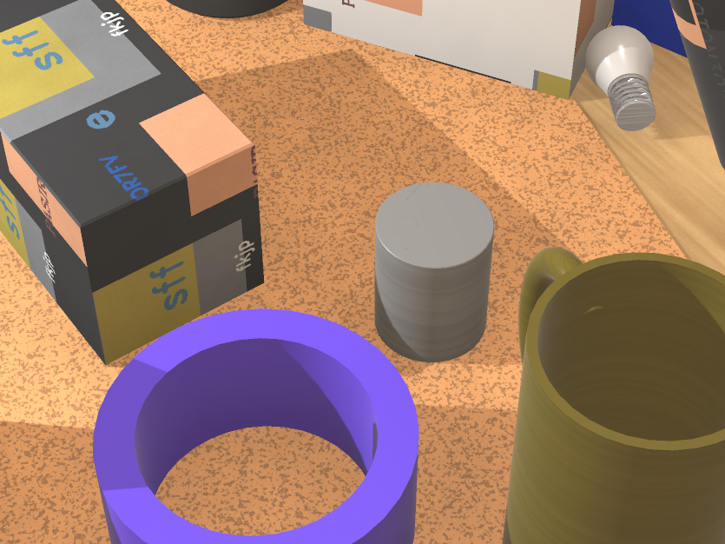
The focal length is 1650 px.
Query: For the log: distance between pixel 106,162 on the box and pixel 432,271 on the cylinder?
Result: 12 cm.
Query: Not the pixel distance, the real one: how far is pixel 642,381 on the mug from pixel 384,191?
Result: 17 cm.
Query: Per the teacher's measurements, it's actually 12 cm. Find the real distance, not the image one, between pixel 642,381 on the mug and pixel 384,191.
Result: 12 cm.
